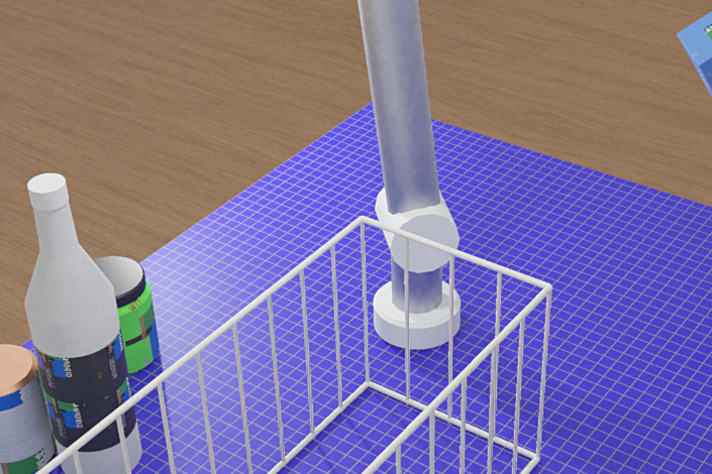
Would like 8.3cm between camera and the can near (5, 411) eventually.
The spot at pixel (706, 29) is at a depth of 125.5cm.
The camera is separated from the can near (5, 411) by 114.3cm.
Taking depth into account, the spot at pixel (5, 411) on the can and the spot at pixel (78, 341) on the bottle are 11cm apart.
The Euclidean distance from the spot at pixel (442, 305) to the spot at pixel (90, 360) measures 39.2cm.
